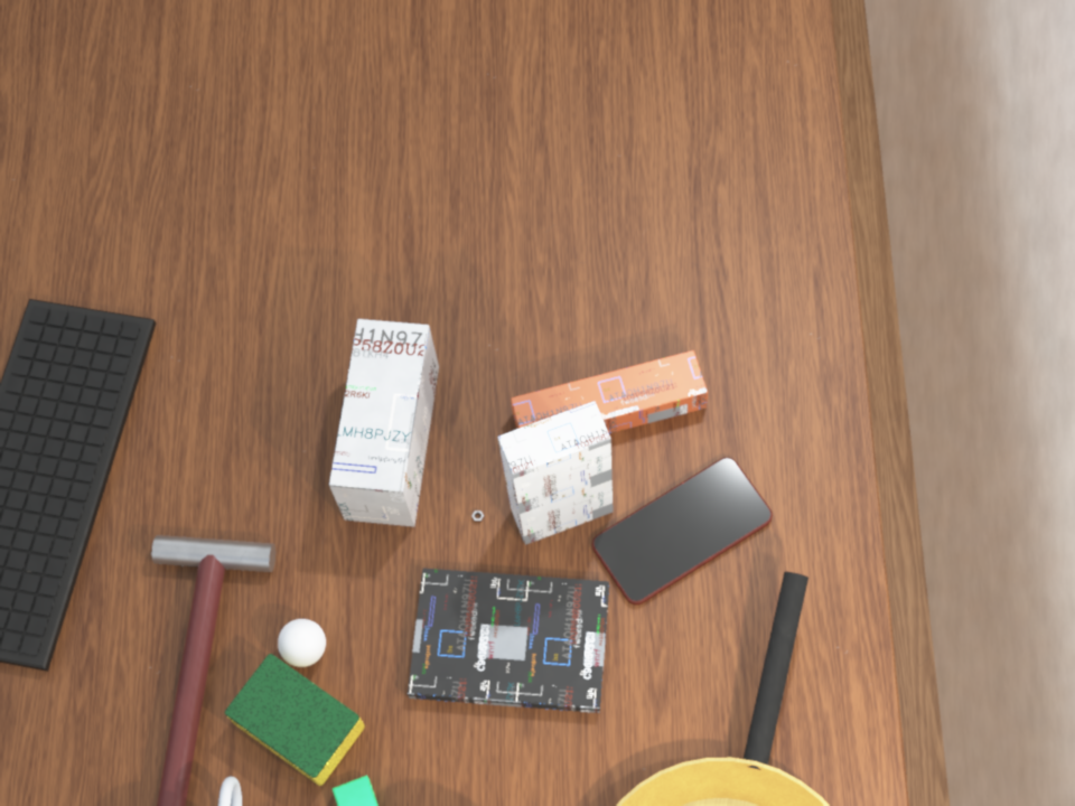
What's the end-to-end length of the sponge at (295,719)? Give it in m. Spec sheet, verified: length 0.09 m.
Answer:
0.09
